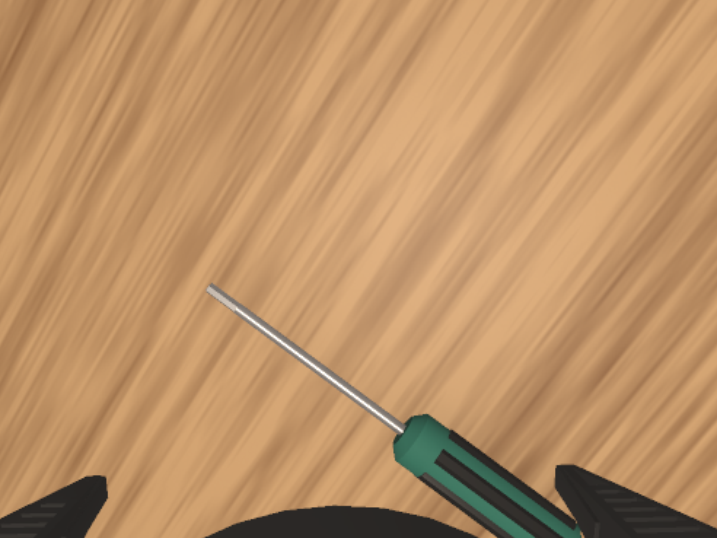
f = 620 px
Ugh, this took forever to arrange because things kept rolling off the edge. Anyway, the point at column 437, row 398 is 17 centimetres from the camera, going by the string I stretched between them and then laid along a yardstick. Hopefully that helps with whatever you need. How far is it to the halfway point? 8.5 centimetres
